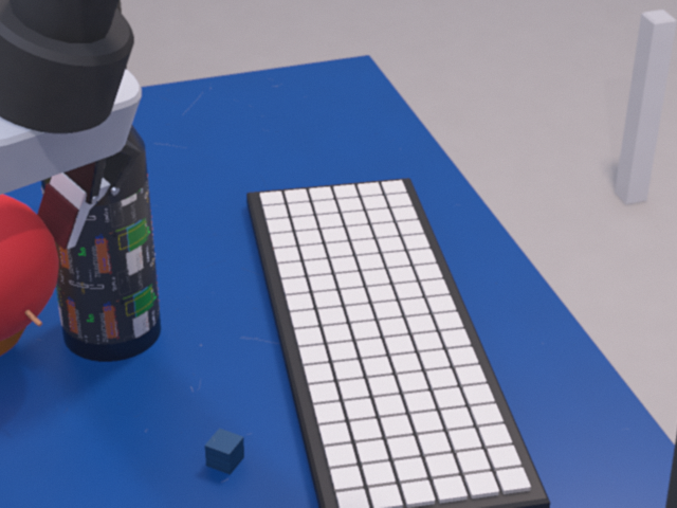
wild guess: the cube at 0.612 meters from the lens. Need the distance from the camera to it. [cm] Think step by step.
True size: about 2.4 cm
Opposite edges: (205, 444), (243, 458)
Size in pixels = sqrt((243 - 205)^2 + (458 - 444)^2) = 40 px
Focal length: about 1330 px
Depth = focal length * true size / size in pixels = 1330 * 2.4 / 40 = 79.8 cm
